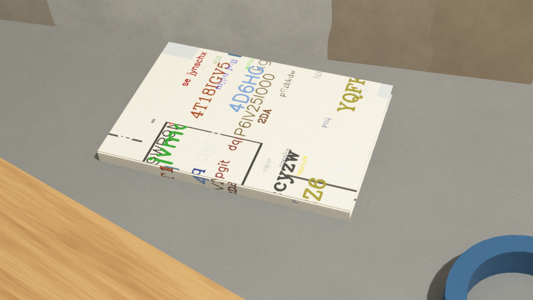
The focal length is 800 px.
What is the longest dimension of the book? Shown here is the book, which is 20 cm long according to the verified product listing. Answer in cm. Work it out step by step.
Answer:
Actual size = 20.0 cm (from the question)
Answer: 20.0 cm
